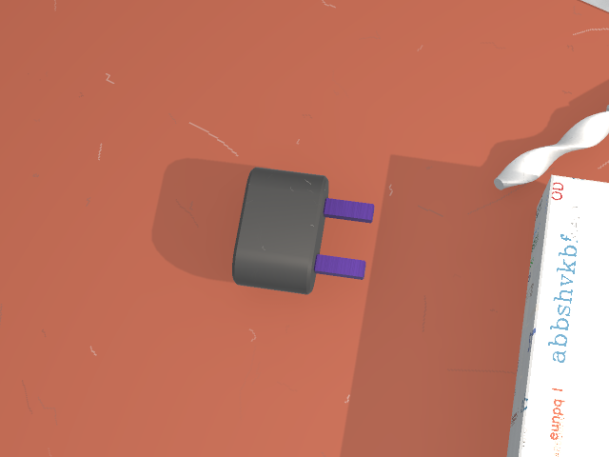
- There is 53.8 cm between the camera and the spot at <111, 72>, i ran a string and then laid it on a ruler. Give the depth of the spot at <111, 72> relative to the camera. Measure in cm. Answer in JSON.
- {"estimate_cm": 53.8}
